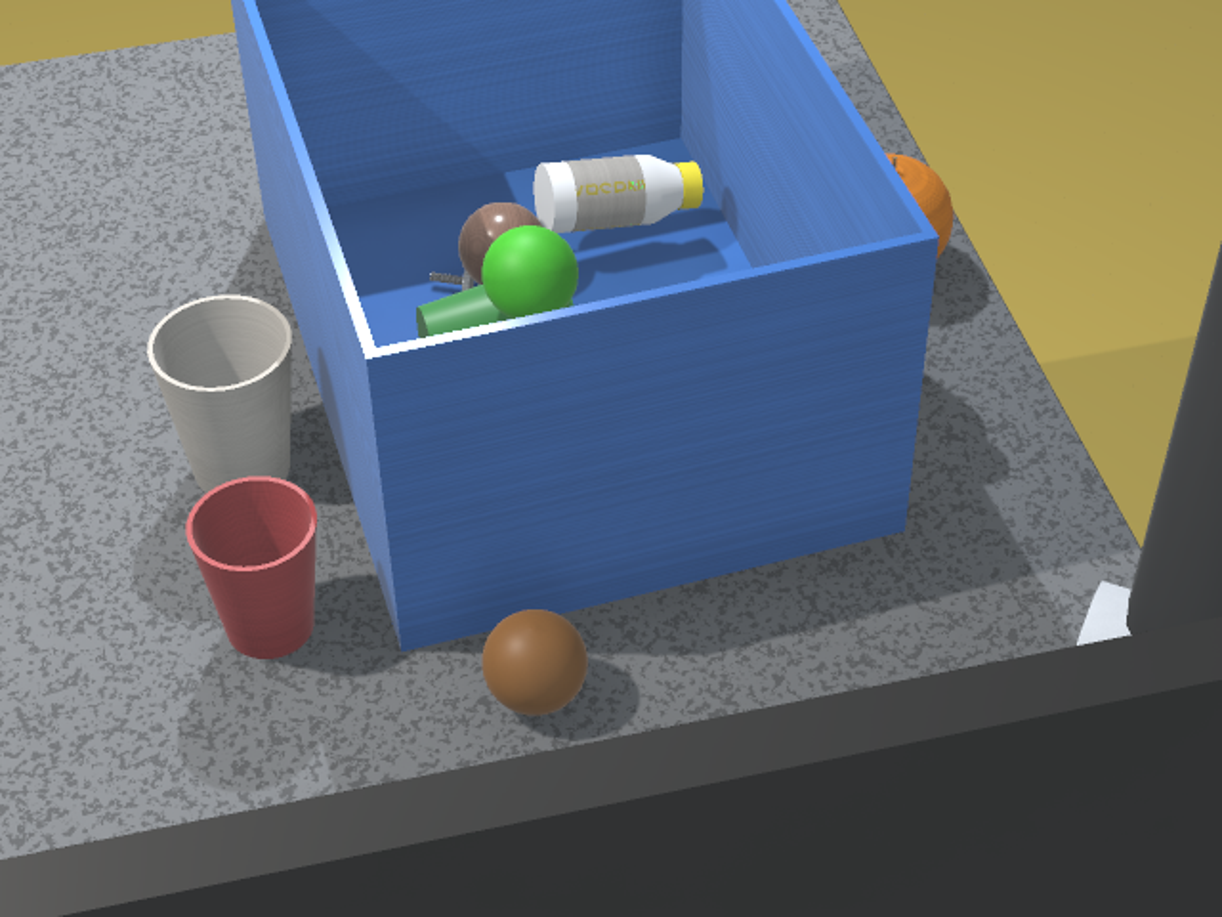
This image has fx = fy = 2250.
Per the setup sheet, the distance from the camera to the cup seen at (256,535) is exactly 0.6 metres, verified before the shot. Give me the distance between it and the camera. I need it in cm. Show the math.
Distance from the camera = 60.0 cm (given)
So the depth is 60.0 cm.
